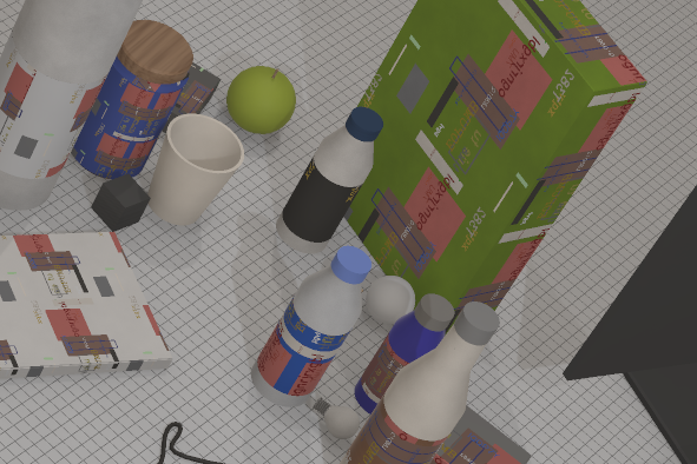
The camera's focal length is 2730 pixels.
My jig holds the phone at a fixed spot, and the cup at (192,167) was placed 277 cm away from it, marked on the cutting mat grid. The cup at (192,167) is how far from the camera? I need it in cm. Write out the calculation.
Distance from the camera ≈ 277.0 cm (given)
Answer: 277.0 cm
